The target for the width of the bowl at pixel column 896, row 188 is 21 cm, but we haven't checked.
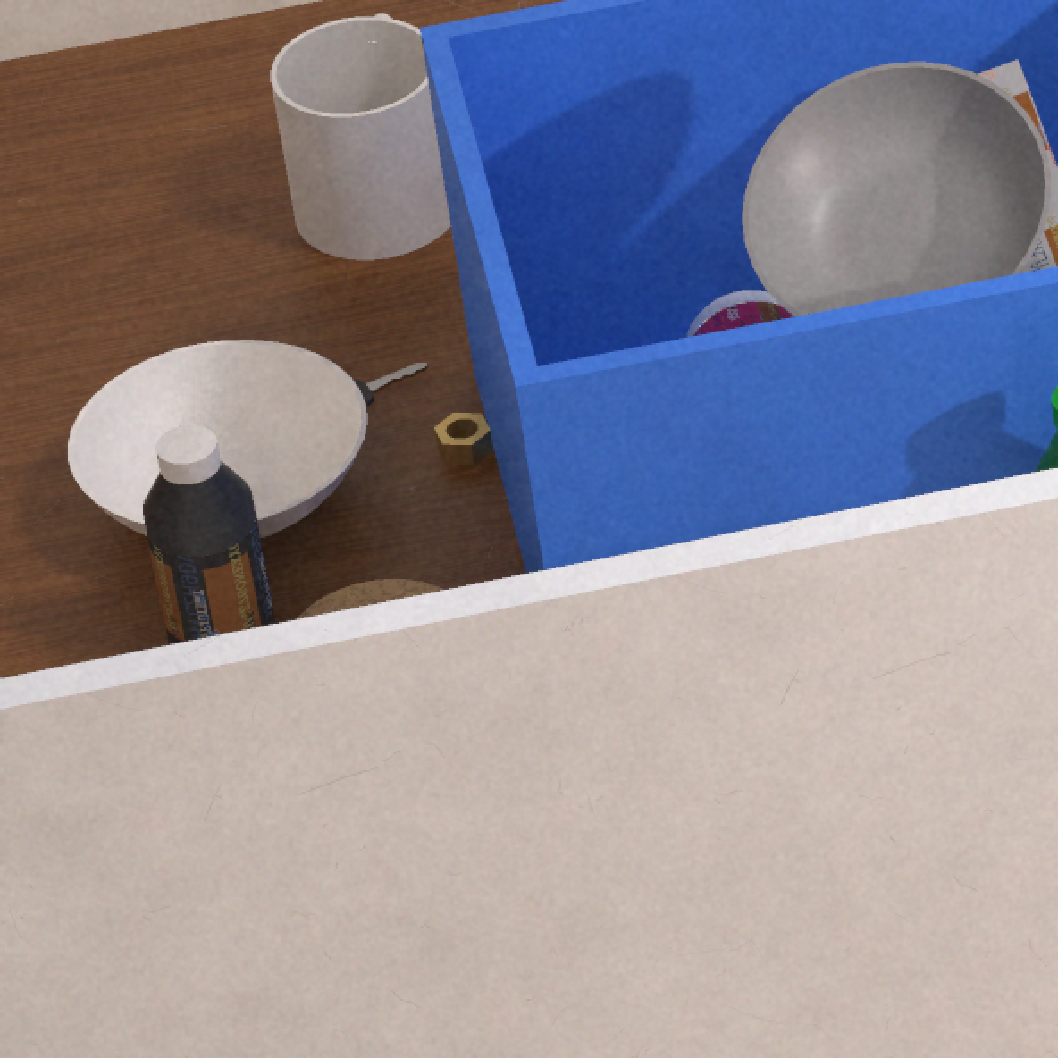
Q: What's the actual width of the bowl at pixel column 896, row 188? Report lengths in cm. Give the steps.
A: Distance from the camera ~ 380.4 cm
Edge pixels: (744, 209), (1044, 151)
Span in the image = sqrt((1044 - 744)**2 + (209 - 151)**2) = 306 px
Focal length ~ 7810 px
Real span = distance from the camera * span in the image / focal length = 380.4 * 306 / 7810 = 14.9 cm
